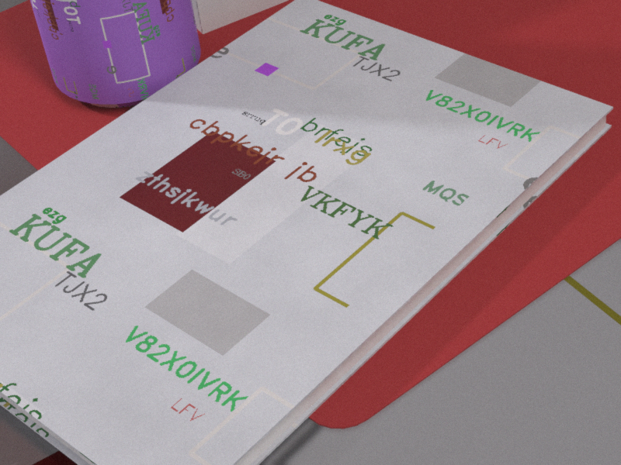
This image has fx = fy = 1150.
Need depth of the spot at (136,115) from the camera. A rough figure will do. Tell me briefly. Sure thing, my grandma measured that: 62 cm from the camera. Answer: Depth: 62 cm.
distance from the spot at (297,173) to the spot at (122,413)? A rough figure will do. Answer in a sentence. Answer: It comes to 16 cm.
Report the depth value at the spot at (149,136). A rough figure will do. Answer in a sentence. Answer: That's 60 cm.
